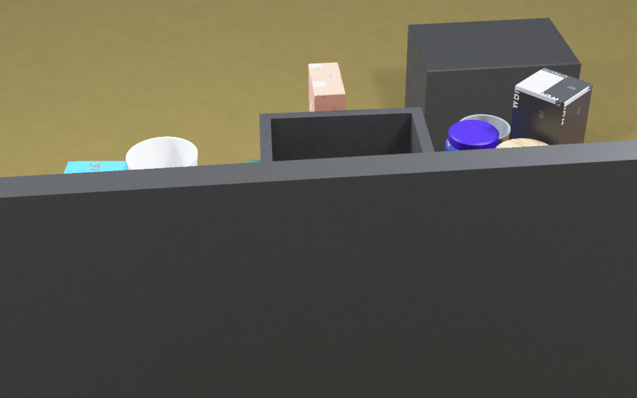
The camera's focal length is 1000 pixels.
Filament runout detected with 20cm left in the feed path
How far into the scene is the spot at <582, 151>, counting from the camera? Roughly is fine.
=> 55cm
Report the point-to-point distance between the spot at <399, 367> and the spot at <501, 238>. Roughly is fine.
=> 11cm
